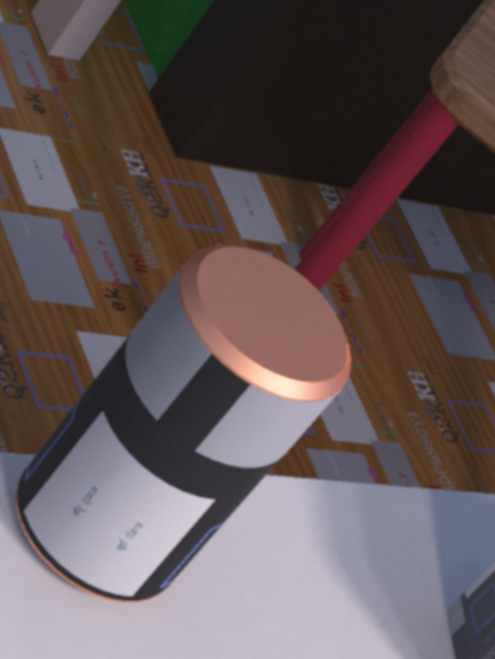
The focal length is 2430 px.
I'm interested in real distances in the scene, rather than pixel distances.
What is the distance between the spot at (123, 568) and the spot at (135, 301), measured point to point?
Roughly 144 cm.
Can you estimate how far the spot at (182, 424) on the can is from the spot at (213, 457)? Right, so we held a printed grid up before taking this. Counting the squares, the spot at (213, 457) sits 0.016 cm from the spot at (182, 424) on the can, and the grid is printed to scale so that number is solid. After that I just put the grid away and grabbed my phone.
That 0.016 cm doesn't fit this picture. I'd estimate 1.6 cm.
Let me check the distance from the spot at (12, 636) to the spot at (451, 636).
Roughly 20.2 cm.
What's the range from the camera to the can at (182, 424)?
Roughly 78.8 cm.
